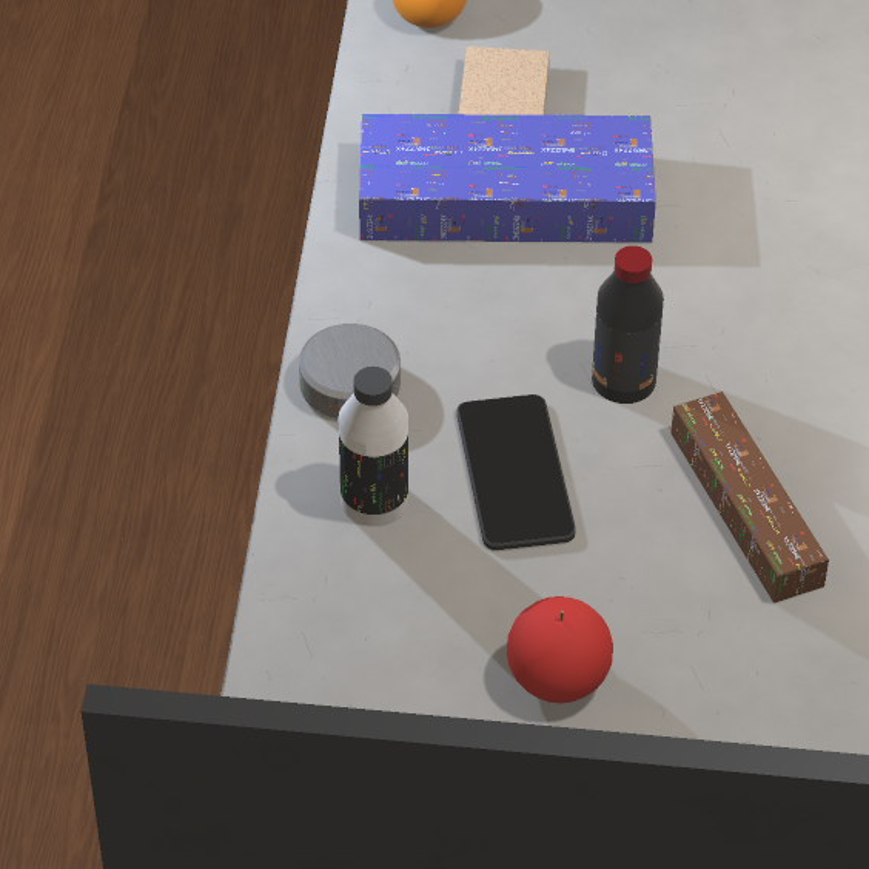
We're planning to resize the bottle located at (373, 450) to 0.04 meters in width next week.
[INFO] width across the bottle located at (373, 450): 0.05 meters
